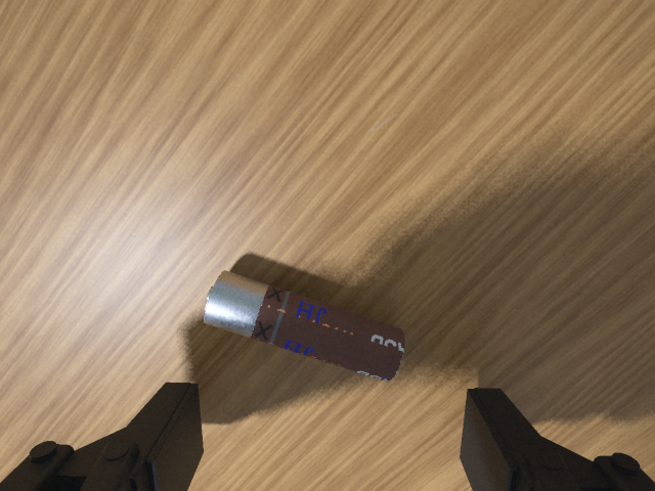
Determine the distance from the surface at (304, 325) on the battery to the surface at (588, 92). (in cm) approx. 8.7 centimeters
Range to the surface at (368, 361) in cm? approx. 9.7 centimeters
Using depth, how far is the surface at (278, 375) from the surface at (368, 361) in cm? approx. 3.2 centimeters
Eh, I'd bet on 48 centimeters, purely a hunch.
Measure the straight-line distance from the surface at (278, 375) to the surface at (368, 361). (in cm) approx. 3.2 centimeters
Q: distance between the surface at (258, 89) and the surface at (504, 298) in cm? approx. 8.4 centimeters
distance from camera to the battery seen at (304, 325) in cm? approx. 9.6 centimeters
